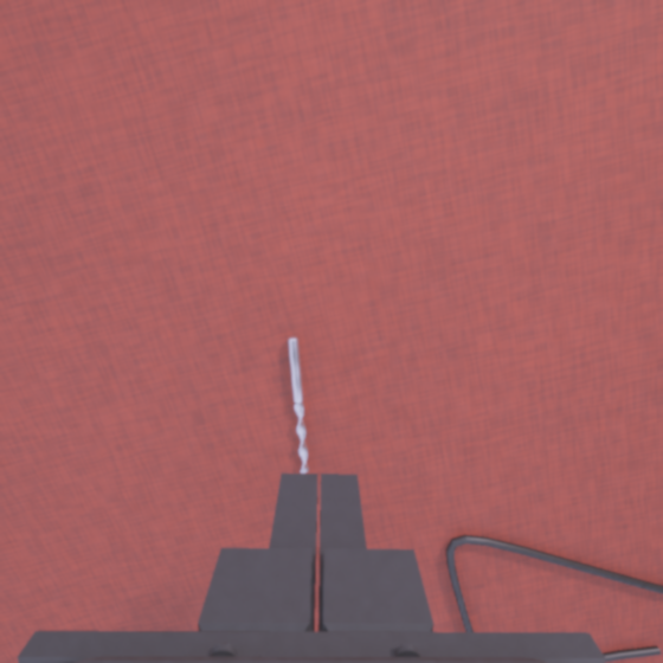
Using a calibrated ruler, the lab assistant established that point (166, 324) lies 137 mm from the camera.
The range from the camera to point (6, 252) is 129 mm.
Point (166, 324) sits 137 mm from the camera.
